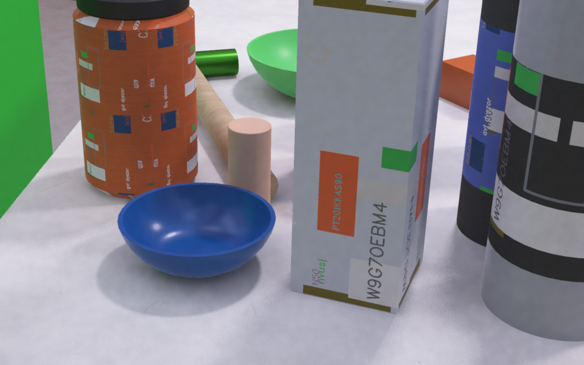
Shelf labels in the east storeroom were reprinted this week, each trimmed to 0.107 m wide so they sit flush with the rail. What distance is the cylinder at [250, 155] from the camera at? About 0.617 m
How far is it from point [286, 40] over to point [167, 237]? About 0.373 m
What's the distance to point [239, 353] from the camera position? About 0.508 m
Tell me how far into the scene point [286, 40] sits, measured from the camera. About 0.929 m
